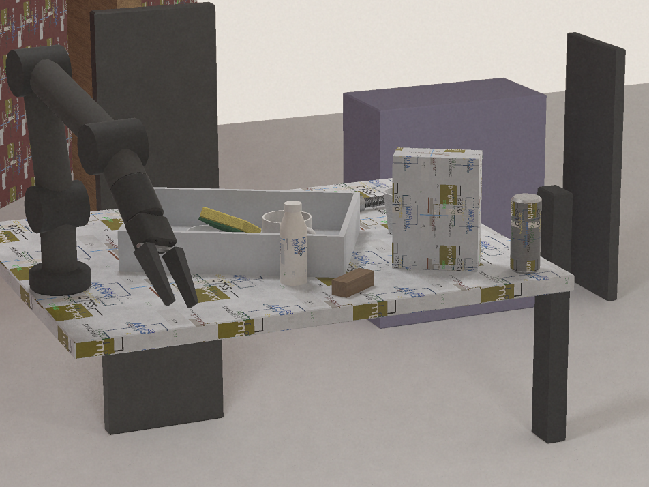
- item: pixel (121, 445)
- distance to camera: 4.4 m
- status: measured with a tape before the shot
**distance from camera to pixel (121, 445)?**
4.4 m

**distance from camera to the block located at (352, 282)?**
3.03 m

